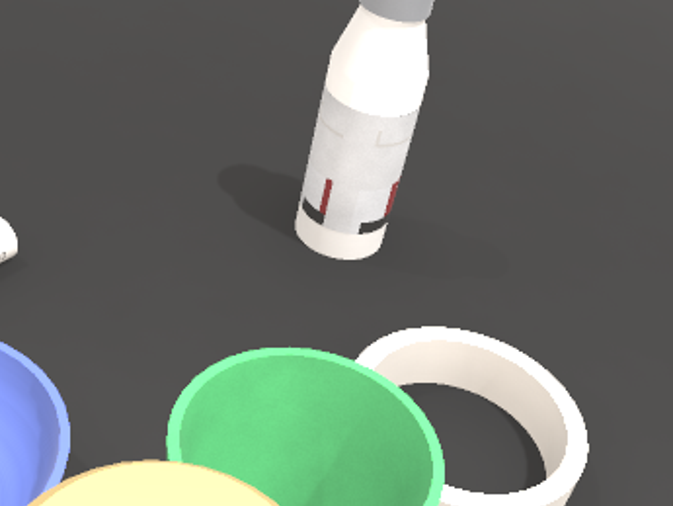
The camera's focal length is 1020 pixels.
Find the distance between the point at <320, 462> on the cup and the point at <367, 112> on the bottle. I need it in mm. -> around 178 millimeters
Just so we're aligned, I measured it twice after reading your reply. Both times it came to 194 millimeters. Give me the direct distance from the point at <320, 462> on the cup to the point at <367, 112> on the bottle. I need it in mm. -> 194 millimeters
